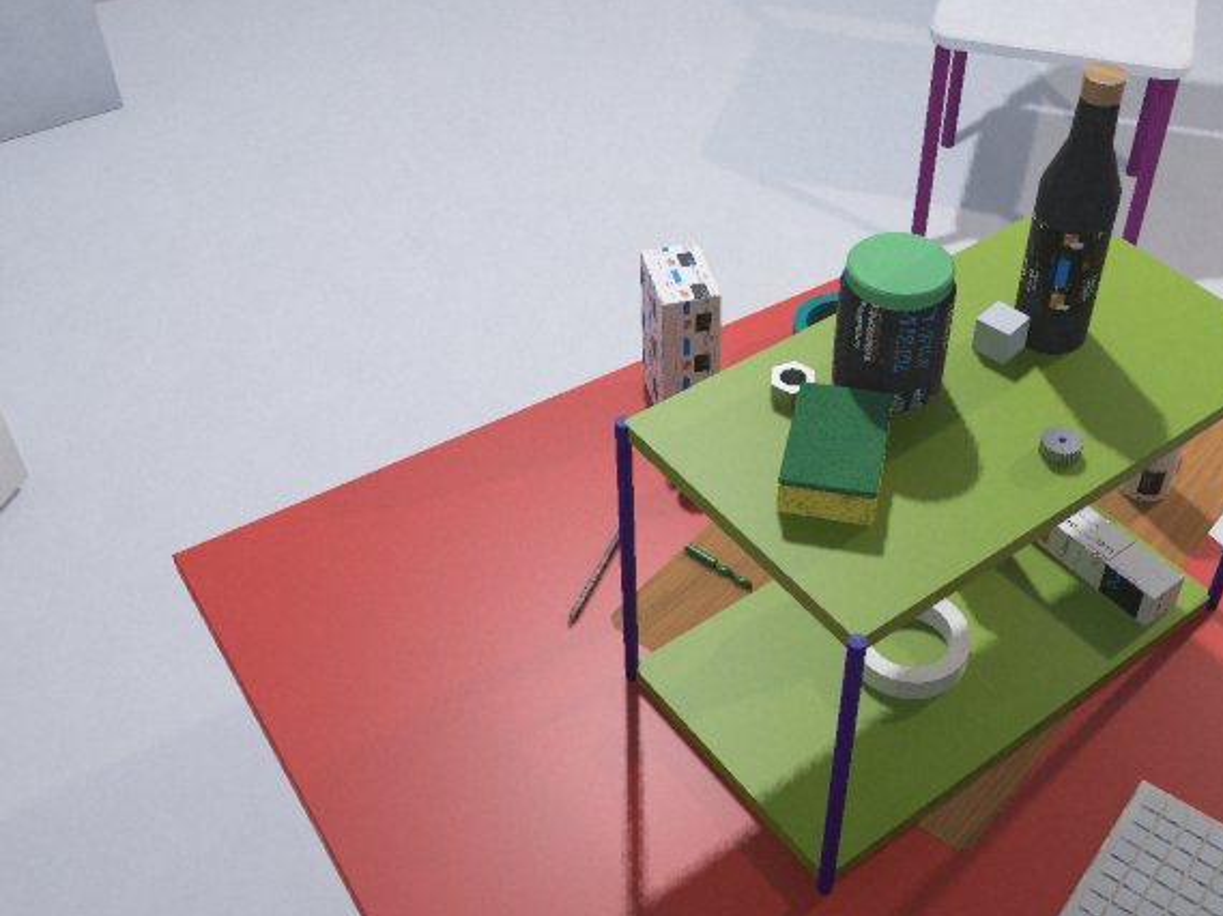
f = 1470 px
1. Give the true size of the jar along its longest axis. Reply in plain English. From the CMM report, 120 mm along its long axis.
120 mm, as you mentioned.
